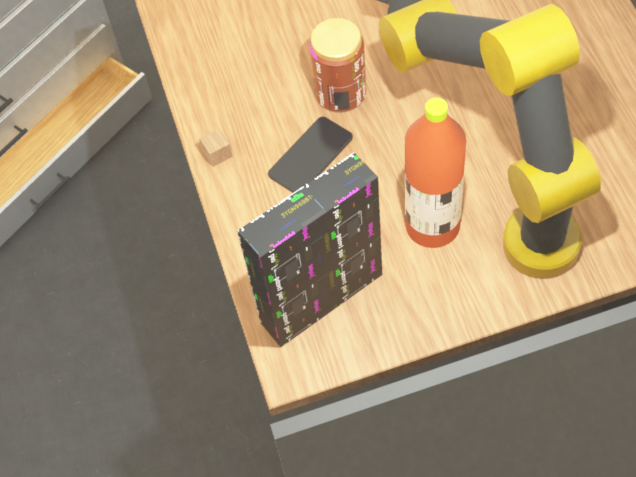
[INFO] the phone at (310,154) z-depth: 1.91 m
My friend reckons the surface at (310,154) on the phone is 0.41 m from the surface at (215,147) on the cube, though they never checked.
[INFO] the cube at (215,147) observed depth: 1.9 m
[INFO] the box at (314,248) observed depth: 1.59 m
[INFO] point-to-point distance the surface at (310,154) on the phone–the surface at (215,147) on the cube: 0.16 m
